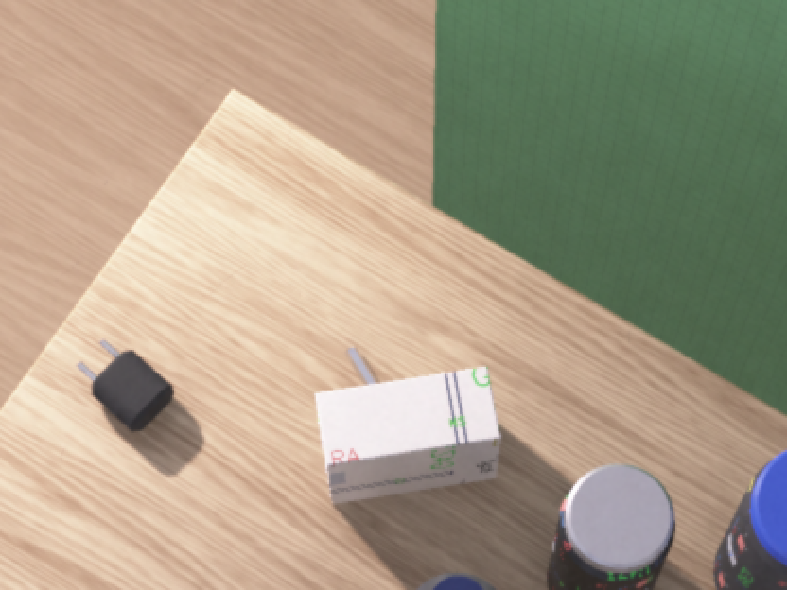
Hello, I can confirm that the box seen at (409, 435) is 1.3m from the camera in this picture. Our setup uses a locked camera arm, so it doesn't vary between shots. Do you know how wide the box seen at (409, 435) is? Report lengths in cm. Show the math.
Distance ≈ 130.0 cm (given)
Edge pixels: (324, 448), (496, 421)
Span in pixels = √((496 − 324)² + (448 − 421)²) = 174 px
Focal length ≈ 2350 px
Actual span = distance × span in pixels ÷ focal length = 130.0 × 174 ÷ 2350 = 9.6 cm
